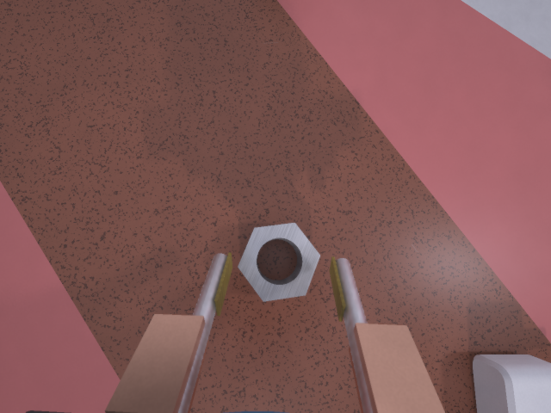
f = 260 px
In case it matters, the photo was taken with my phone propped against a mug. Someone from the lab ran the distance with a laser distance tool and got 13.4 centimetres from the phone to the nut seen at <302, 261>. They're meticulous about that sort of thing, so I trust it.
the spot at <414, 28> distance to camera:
18.4 centimetres
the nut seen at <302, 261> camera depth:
13.4 centimetres
